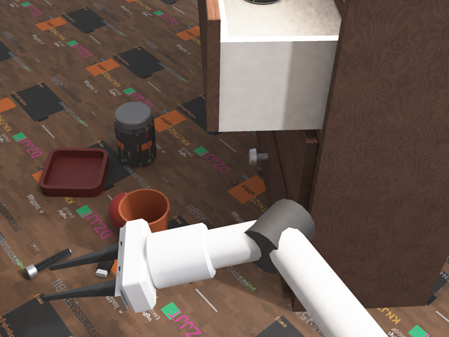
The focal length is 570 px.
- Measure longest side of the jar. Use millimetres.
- About 110 millimetres
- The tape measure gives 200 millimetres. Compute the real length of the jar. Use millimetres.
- 200 millimetres
